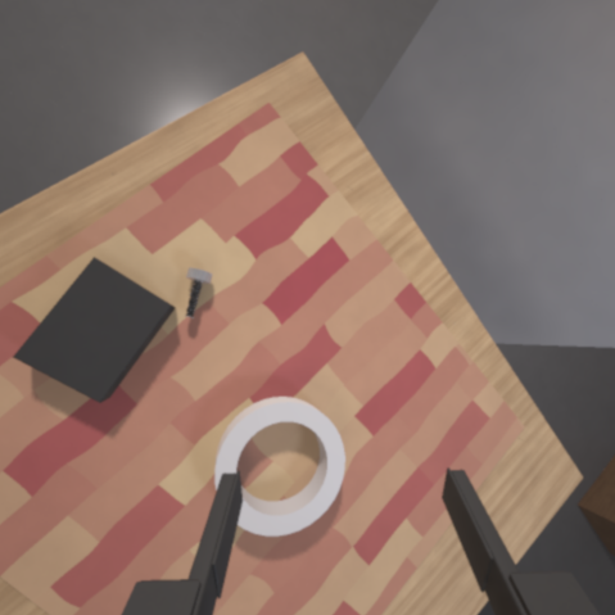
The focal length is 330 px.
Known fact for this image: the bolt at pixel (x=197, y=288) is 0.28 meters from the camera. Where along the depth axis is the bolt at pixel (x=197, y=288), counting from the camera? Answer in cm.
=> 28 cm
